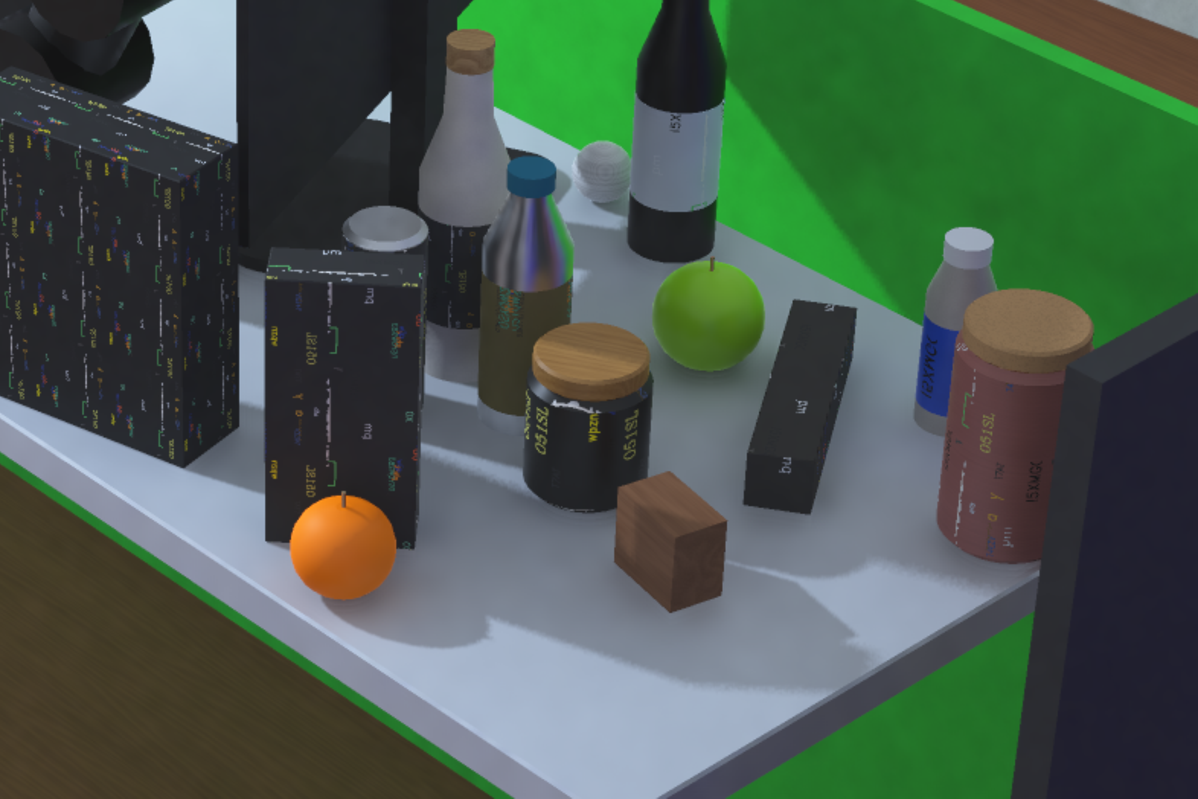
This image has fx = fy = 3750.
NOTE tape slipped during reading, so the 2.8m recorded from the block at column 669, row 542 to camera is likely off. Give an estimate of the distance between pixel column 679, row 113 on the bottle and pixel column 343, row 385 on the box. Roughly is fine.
0.4m

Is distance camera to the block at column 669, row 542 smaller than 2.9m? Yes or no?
Yes

